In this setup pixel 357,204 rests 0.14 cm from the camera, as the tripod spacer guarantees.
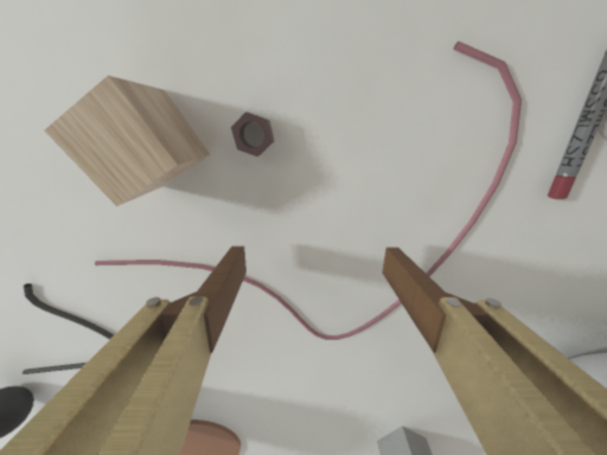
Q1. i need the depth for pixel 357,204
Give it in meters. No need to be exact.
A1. I think there's been a mix-up: it looks like 0.14 metres, not 0.14 cm.

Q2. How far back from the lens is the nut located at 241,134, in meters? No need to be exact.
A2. 0.12 metres

